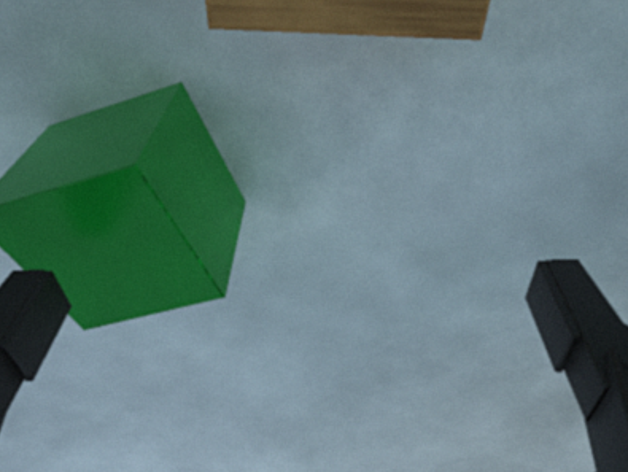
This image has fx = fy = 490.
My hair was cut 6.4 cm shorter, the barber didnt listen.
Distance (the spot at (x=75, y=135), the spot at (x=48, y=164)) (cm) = 1.4
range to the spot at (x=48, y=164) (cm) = 13
